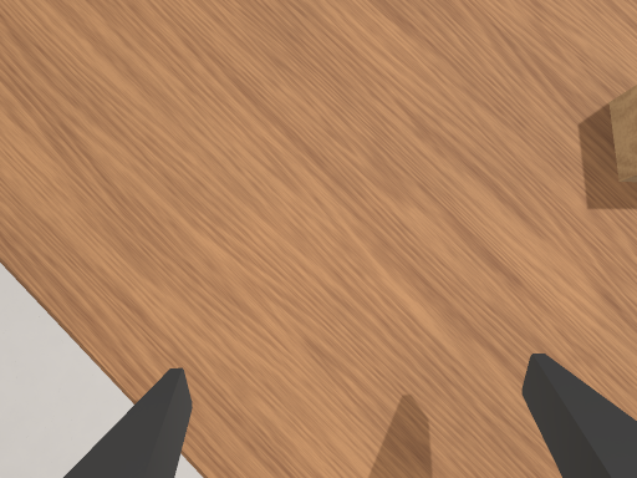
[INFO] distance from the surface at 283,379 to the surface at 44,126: 14.8 centimeters
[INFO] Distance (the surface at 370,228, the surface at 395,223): 1.1 centimeters
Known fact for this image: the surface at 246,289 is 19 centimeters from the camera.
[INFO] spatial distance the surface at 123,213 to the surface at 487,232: 15.8 centimeters
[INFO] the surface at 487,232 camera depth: 20.3 centimeters
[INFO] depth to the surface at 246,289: 19 centimeters
